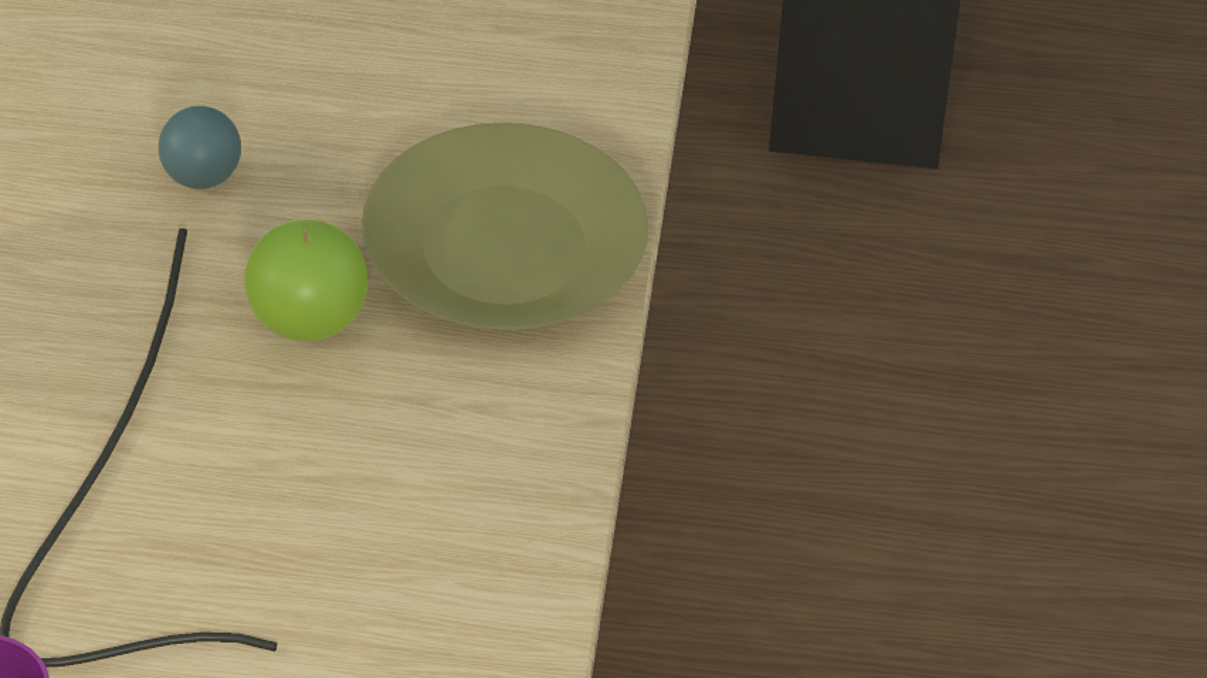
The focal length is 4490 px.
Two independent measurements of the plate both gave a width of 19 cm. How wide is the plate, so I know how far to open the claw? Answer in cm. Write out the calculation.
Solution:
Real span = 19.0 cm (as stated)
No estimate is needed, so the answer is 19.0 cm.
